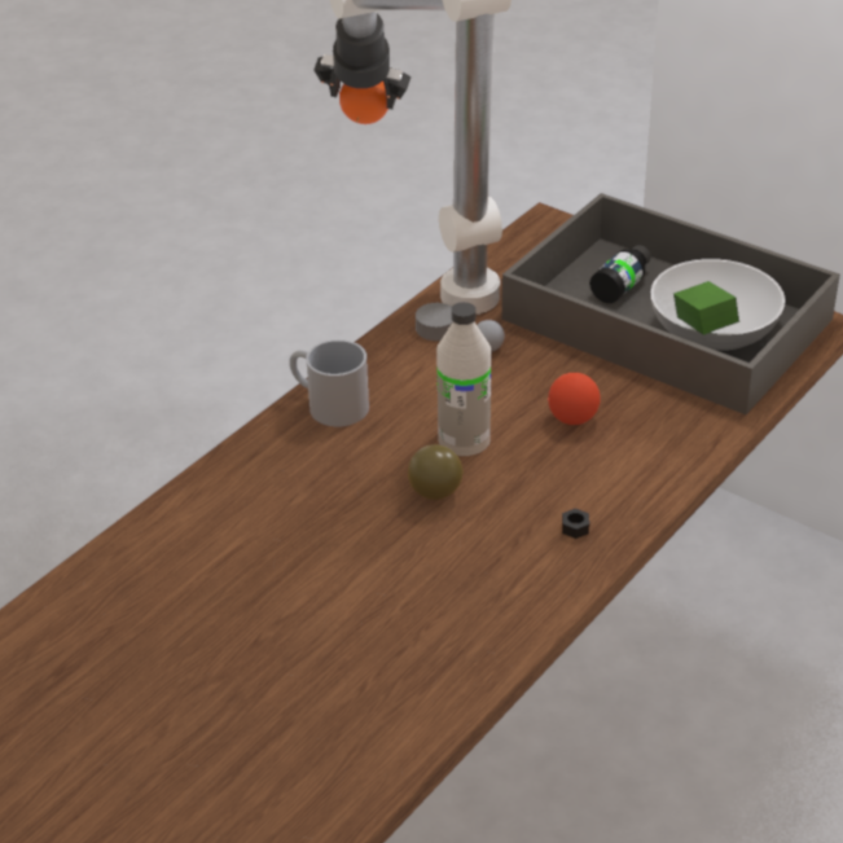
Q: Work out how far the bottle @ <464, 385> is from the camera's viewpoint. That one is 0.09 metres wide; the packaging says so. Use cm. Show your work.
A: Physical size = 9.0 cm (your figure)
Edge pixels: (438, 378), (490, 378)
Size in pixels = 490 − 438 = 52 px
Focal length ≈ 1680 px
Distance from the camera = focal length × physical size / size in pixels = 1680 × 9.0 / 52 = 290.8 cm
